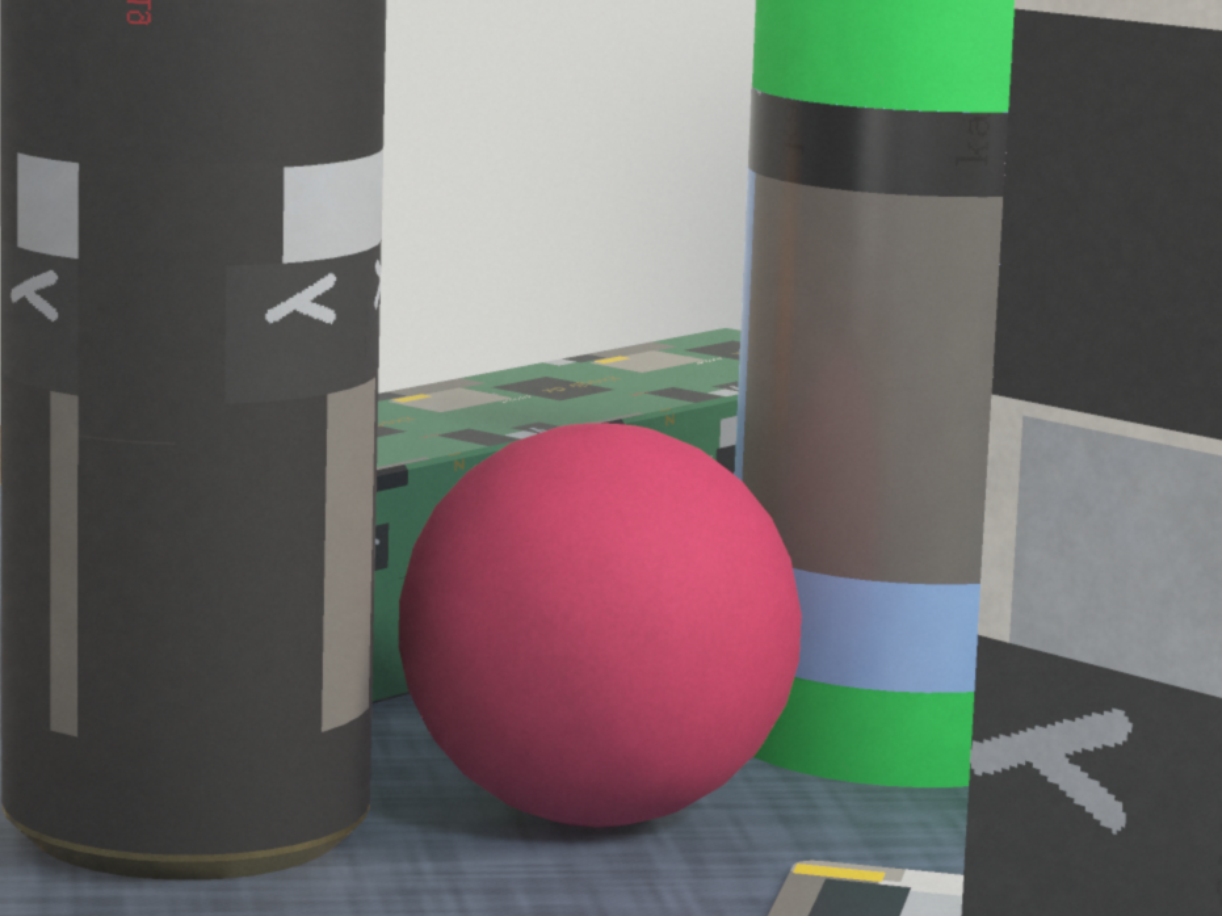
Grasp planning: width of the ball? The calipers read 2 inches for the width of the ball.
Based on your figure, 2 inches.
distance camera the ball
Depth: 18 inches.
